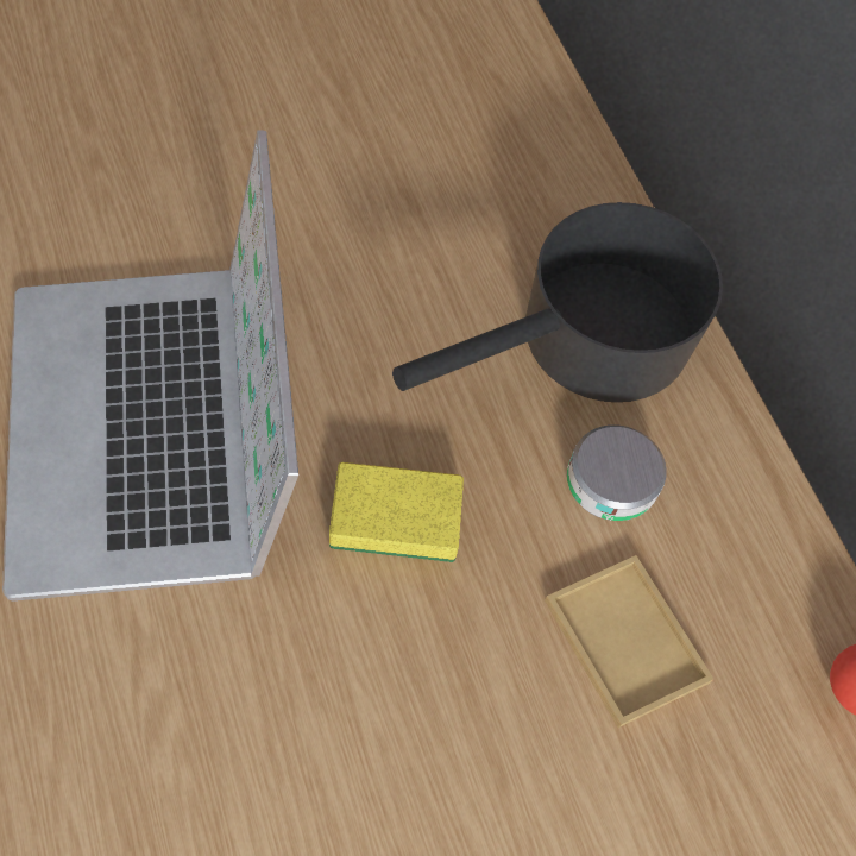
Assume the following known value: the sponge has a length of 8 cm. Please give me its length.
8 cm.
